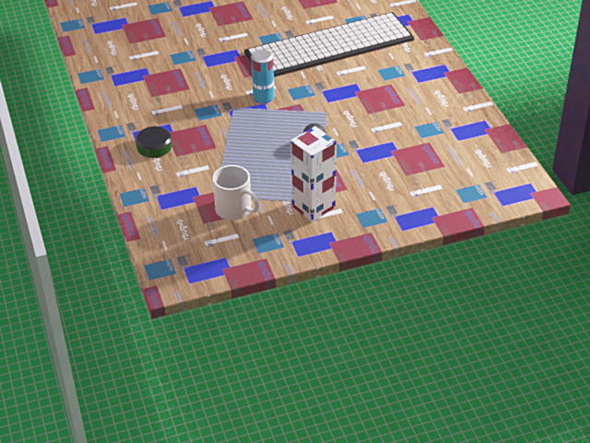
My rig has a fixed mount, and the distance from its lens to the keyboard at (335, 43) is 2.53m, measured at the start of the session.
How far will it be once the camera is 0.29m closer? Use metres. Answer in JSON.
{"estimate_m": 2.24}
